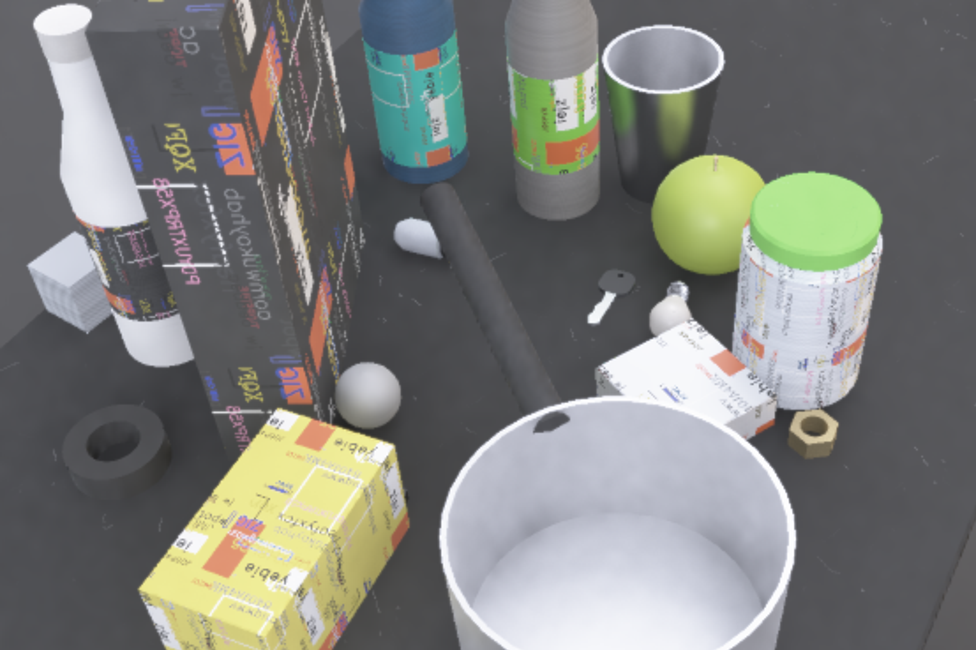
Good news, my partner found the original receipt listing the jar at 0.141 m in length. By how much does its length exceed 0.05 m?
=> 0.091 m
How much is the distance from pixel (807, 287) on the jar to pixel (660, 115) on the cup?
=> 0.21 m
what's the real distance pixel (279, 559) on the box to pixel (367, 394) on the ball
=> 0.153 m
